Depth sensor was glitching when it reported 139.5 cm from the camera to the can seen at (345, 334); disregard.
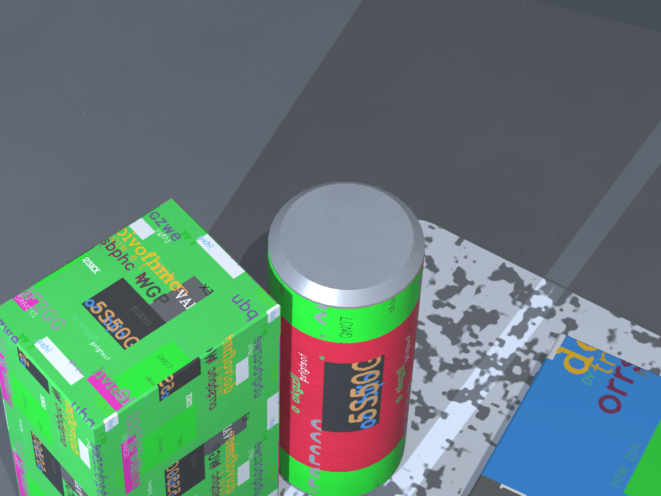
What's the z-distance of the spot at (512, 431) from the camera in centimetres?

74.3 cm

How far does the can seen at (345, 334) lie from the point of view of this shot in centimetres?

71.8 cm

